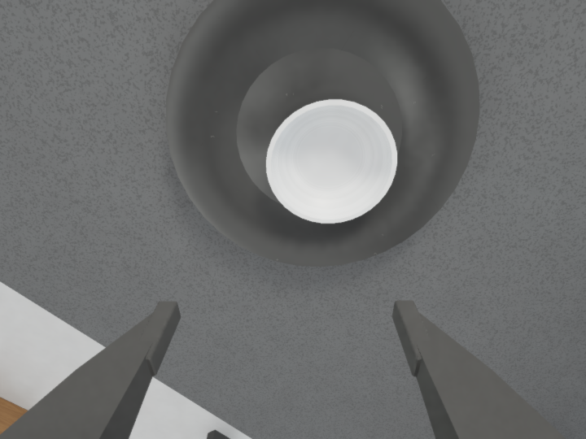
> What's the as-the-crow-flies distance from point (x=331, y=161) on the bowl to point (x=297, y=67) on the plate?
About 6.2 cm.
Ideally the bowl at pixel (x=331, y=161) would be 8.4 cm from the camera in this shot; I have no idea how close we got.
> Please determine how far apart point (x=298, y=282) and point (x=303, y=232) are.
About 6.1 cm.
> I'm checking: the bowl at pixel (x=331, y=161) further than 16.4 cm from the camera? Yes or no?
Yes.
